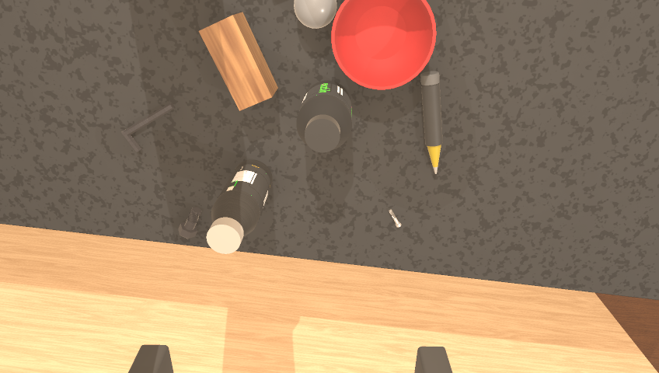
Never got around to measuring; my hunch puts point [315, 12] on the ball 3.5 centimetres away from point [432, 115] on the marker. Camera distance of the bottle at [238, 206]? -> 40.7 centimetres, roughly.
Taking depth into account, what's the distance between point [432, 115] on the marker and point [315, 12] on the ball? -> They're about 15.5 centimetres apart.
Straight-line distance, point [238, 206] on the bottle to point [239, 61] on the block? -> It comes to 13.5 centimetres.
